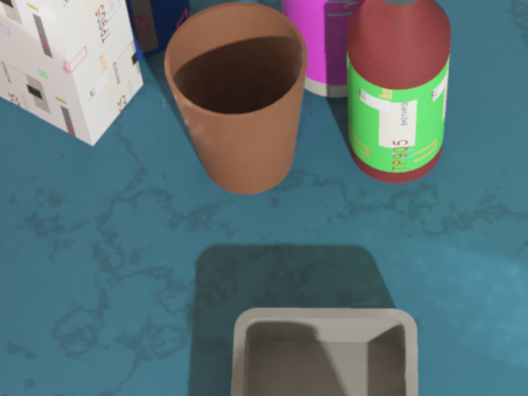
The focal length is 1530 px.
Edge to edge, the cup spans 0.09 m.
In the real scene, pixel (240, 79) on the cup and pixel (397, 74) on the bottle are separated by 0.15 m, point to point.
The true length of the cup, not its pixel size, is 0.13 m.
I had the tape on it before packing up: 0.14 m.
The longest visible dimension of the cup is 0.14 m.
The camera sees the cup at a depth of 1.14 m.
